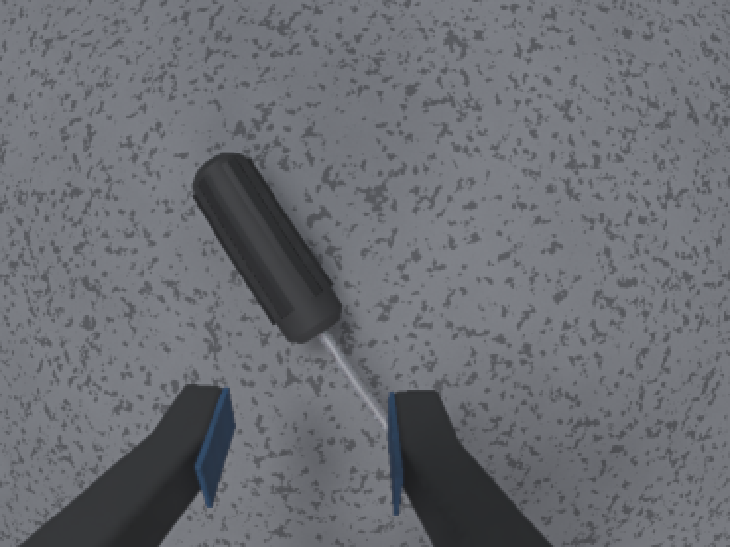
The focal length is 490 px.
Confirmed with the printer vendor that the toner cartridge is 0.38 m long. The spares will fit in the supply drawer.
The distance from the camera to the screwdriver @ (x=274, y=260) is 0.14 m.
